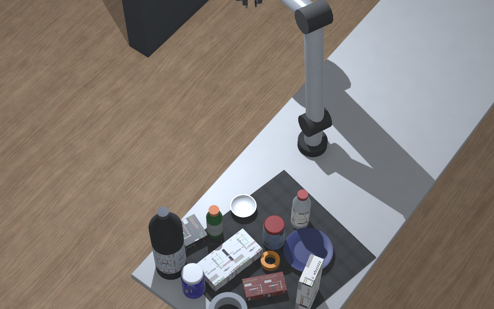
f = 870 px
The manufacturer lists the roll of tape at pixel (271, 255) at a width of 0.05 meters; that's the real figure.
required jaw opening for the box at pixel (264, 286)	0.06 meters
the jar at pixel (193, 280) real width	0.06 meters
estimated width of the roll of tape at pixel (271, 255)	0.05 meters
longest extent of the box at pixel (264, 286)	0.11 meters
